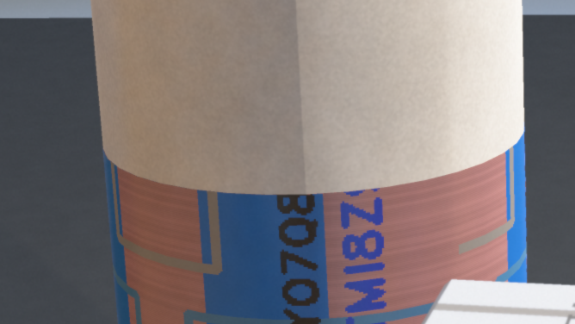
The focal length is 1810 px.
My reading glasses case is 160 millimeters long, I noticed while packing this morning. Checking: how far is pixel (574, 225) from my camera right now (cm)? 303.1
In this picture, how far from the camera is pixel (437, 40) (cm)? 29.1
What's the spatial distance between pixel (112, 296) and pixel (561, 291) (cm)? 269.9
